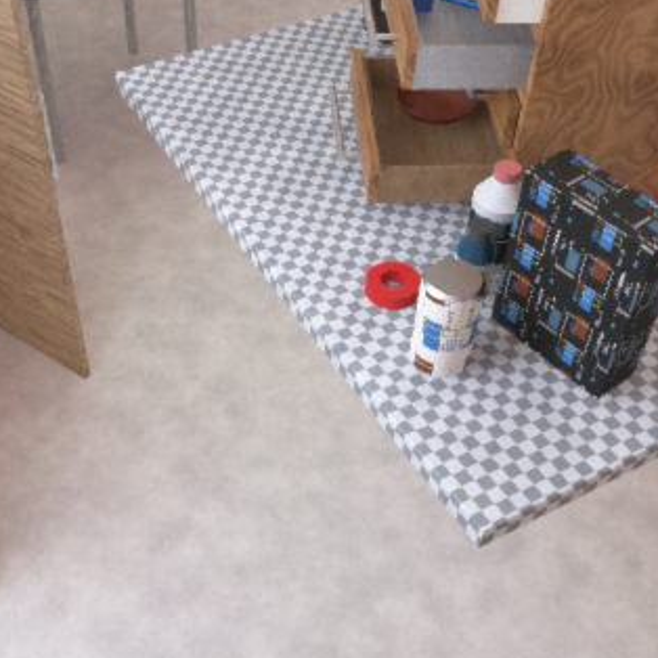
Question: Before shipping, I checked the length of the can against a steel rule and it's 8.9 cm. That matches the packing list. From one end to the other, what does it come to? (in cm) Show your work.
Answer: Physical size ≈ 8.9 cm (your figure)
There's nothing to calculate: the length is 8.9 cm.
